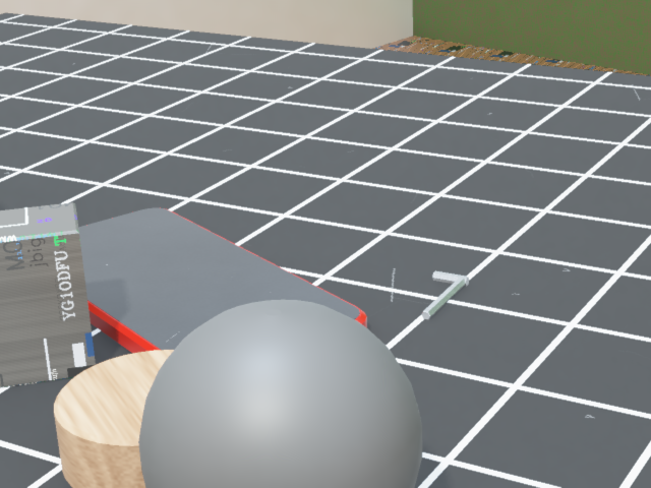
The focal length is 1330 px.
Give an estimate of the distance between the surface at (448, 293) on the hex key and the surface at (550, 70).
Somewhere around 31.2 centimetres.
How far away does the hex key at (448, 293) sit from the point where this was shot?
About 46.3 centimetres from the camera.
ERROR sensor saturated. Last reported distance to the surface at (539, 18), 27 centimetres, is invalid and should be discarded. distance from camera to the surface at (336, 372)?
Around 29.1 centimetres.
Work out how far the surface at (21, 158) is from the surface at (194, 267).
Just about 19 centimetres.
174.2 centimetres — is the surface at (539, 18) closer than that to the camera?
Nope.
